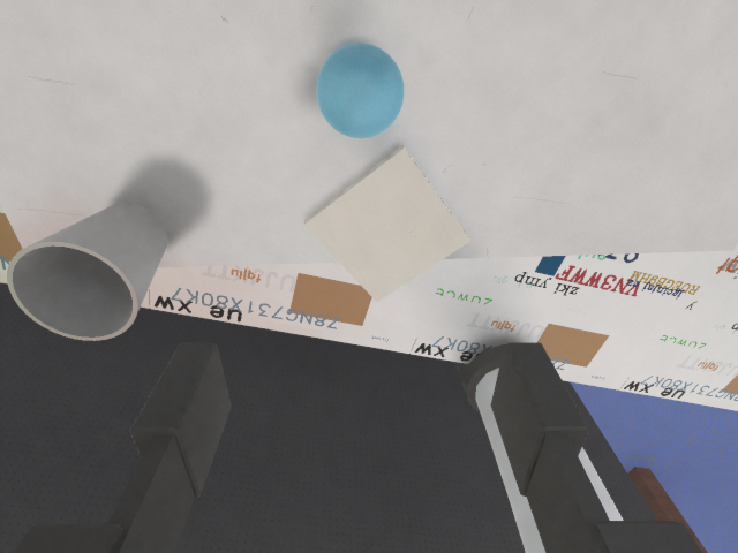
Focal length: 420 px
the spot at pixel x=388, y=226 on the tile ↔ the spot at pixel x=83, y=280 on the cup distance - 23.6 cm
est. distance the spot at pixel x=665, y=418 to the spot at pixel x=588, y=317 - 193.9 cm
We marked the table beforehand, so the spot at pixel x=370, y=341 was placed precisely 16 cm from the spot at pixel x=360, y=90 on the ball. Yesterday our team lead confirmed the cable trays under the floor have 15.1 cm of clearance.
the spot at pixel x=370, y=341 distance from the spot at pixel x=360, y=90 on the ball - 16 cm
